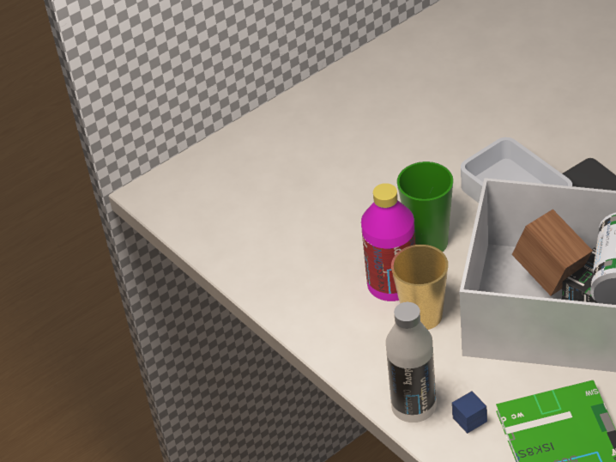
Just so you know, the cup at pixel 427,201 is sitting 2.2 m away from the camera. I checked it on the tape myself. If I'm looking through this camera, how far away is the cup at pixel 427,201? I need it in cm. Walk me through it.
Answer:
Distance from the camera = 220.0 cm (as stated)
There's nothing to calculate: the depth is 220.0 cm.
